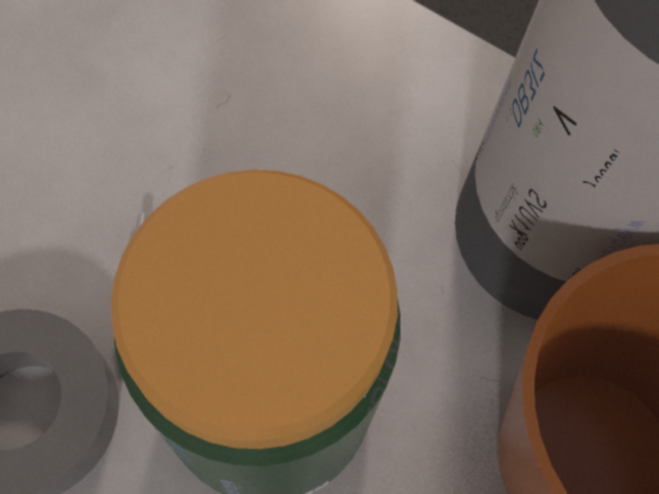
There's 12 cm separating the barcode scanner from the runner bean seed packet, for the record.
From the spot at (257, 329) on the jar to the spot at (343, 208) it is 4 cm.
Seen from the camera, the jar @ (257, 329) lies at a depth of 19 cm.
